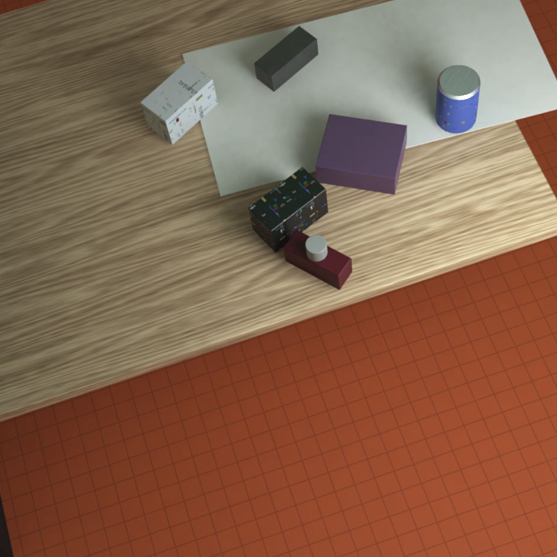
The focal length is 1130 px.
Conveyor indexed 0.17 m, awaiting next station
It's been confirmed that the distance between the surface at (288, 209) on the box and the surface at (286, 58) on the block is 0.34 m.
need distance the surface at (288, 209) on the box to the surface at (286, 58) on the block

The answer is 0.34 m.

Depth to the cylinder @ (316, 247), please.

1.85 m.

